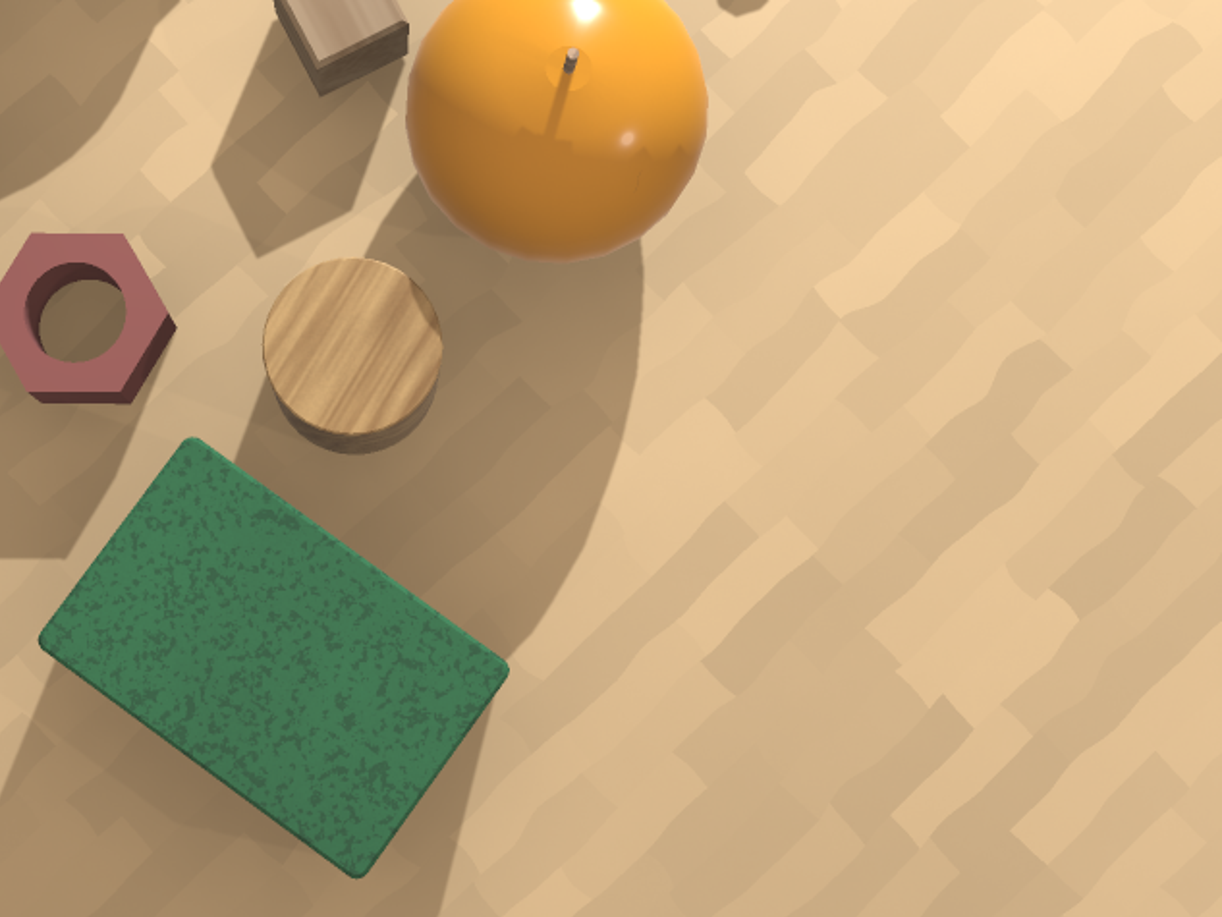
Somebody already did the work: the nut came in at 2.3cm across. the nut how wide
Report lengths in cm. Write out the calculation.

Physical size ~ 2.3 cm (given)
No estimate is needed, so the answer is 2.3 cm.
